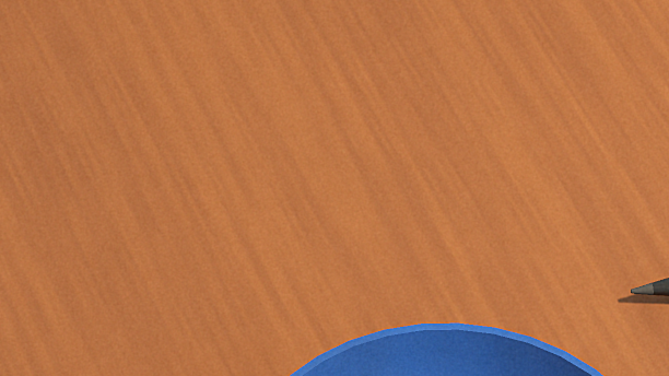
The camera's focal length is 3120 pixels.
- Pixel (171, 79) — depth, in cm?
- 125.3 centimeters
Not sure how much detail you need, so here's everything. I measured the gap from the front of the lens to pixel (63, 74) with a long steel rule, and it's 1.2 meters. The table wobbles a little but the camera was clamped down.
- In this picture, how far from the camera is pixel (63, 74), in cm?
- 120 centimeters
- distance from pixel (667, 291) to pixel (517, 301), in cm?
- 5.4 centimeters
